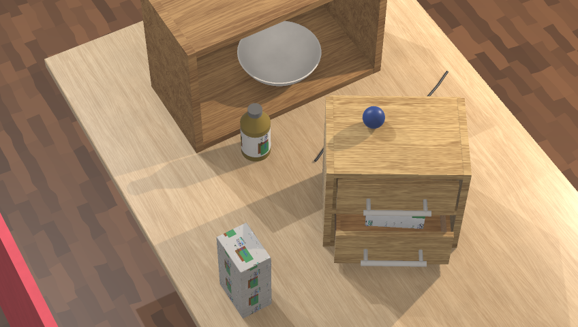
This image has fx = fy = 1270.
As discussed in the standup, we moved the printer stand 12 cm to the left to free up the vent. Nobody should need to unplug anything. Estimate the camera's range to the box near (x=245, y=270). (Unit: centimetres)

About 231 cm

